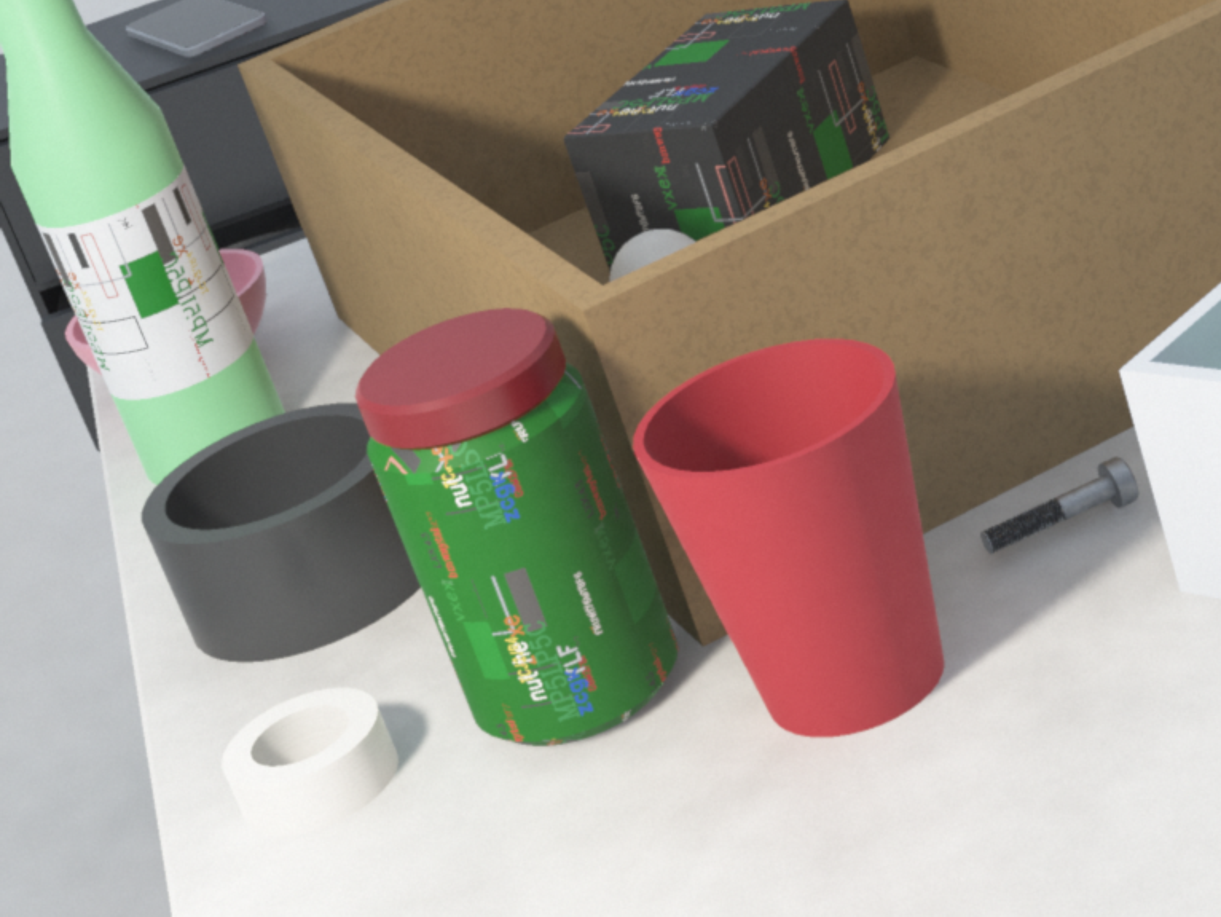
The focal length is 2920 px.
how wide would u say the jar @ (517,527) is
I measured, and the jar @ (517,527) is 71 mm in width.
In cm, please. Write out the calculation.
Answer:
Real size = 7.1 cm (given)
There's nothing to calculate: the width is 7.1 cm.
